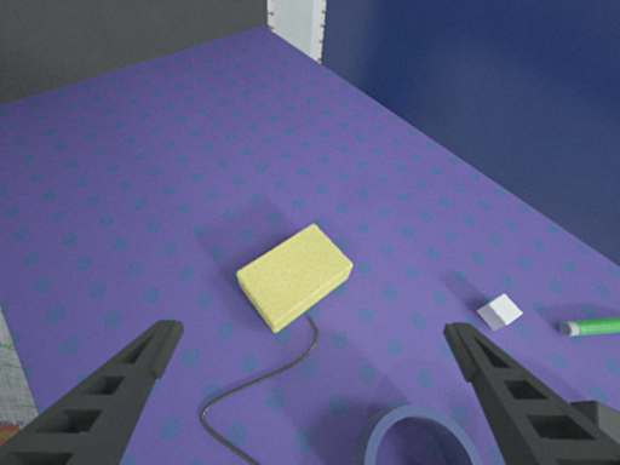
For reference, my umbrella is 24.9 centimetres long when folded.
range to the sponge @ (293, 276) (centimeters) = 30.9
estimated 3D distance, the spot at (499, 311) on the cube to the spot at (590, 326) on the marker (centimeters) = 10.6
